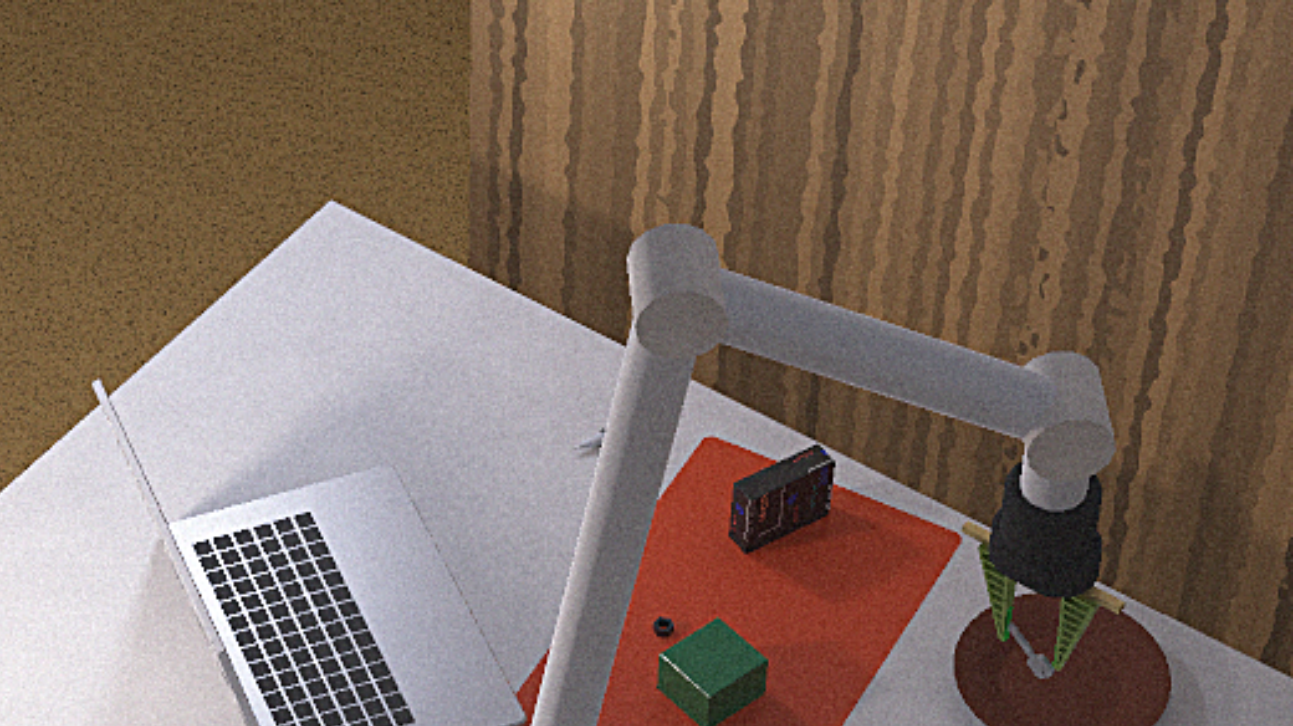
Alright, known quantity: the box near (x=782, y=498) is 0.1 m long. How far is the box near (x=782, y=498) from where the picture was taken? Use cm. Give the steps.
True span ≈ 10.0 cm (as stated)
Opposite edges: (731, 522), (830, 476)
Span in pixels = sqrt((830 - 731)^2 + (522 - 476)^2) = 109 px
Focal length ≈ 3700 px
Distance from the camera = focal length * true span / span in pixels = 3700 * 10.0 / 109 = 339.4 cm
